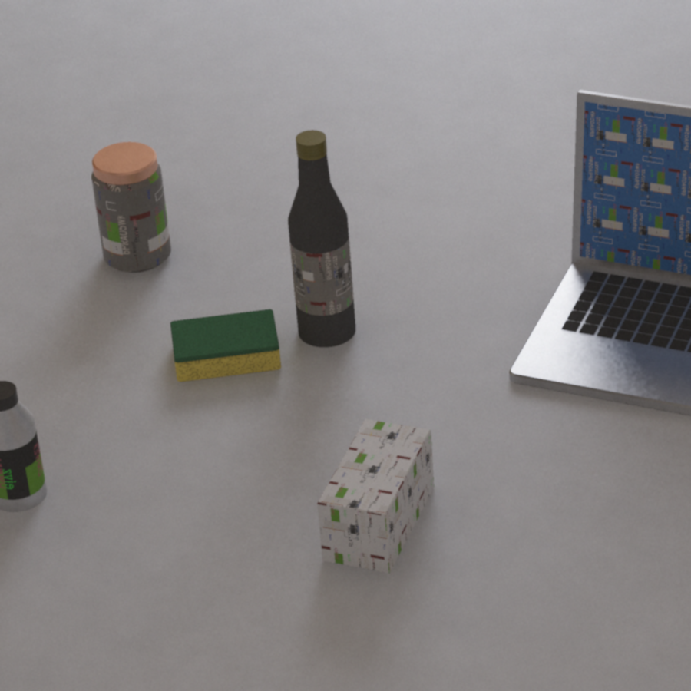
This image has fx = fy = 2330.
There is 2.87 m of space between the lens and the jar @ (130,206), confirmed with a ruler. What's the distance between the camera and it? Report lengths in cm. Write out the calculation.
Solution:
Distance from the camera = 287.0 cm (from the question)
There's nothing to calculate: the depth is 287.0 cm.
